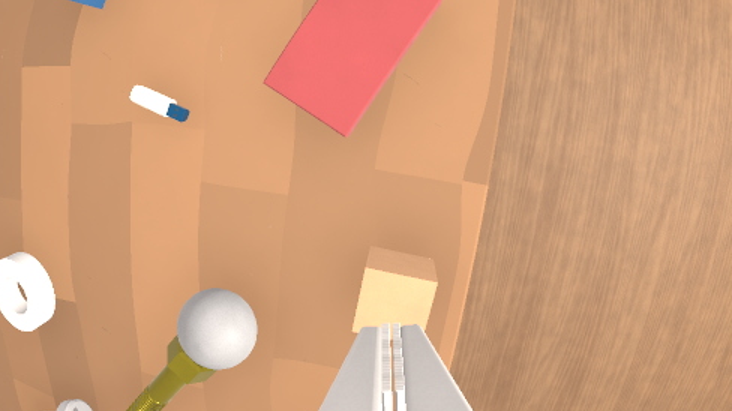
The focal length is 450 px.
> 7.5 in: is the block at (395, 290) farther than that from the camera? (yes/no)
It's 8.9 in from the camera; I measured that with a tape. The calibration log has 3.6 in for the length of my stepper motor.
yes
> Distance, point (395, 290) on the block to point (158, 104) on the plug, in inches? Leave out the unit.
6.7
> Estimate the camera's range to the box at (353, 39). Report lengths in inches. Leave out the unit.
8.6
